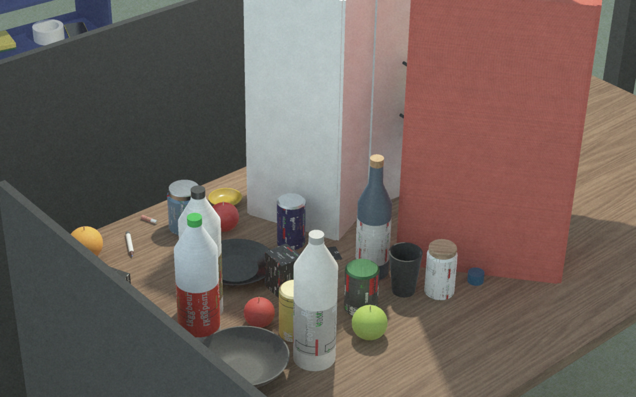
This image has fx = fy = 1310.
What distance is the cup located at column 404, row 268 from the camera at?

around 2.83 m

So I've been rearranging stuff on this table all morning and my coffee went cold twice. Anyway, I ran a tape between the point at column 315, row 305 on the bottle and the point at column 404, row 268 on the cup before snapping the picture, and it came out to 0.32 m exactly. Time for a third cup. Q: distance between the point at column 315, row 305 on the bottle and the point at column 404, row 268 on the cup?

0.32 m

